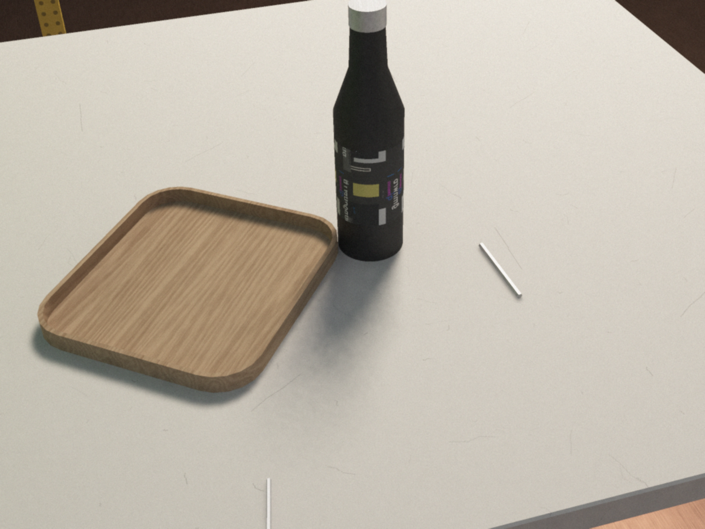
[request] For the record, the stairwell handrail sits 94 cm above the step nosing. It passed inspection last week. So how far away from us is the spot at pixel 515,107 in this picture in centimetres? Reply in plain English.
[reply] The camera is 106.4 cm from the spot at pixel 515,107.
